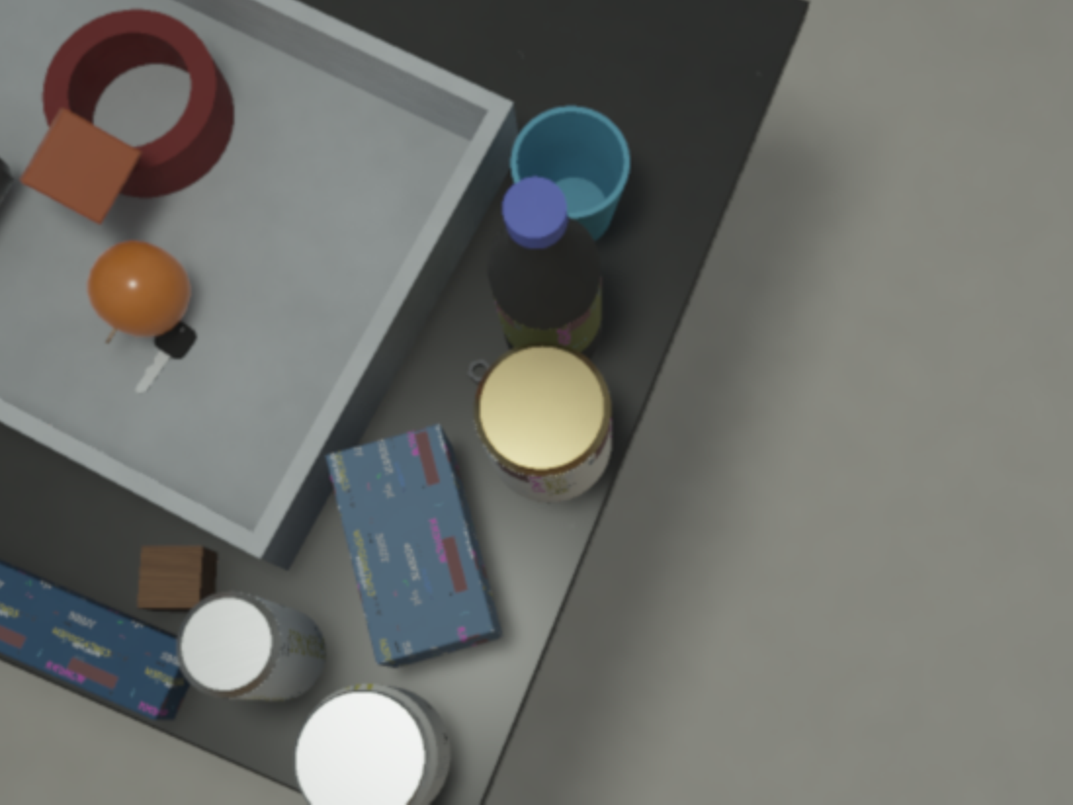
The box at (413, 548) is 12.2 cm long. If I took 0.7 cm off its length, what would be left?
11.5 cm
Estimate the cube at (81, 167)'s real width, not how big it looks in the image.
around 4.9 cm
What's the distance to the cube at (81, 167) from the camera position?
around 85.8 cm
